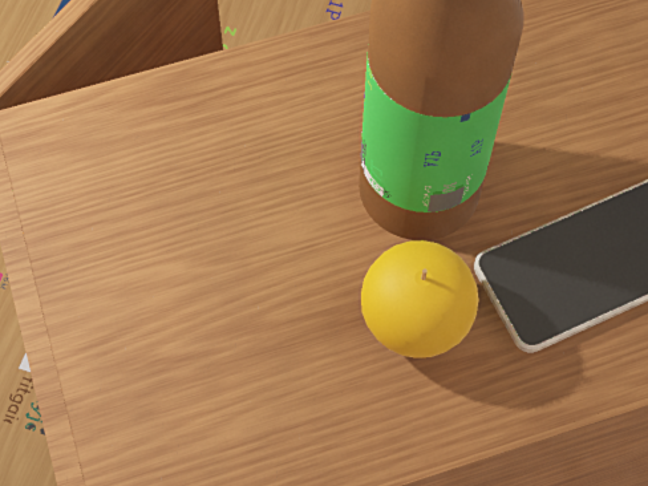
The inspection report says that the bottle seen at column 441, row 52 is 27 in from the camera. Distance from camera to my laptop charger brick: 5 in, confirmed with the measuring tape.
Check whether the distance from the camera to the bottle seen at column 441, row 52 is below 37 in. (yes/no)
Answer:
yes
